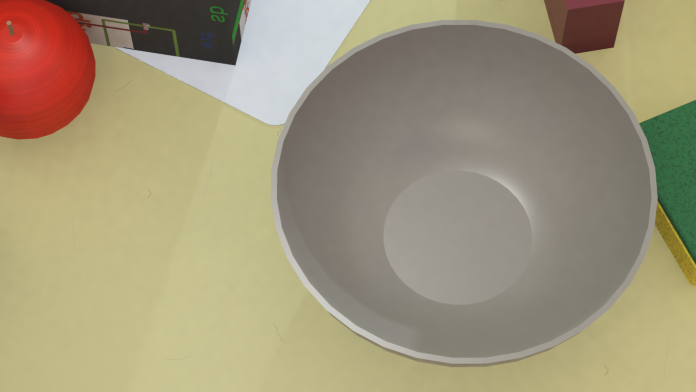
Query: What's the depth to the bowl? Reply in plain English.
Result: Along the camera's viewing axis, the bowl is 96.8cm out.
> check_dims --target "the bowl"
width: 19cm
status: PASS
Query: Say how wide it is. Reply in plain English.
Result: Width-wise, the bowl comes in at 19cm.
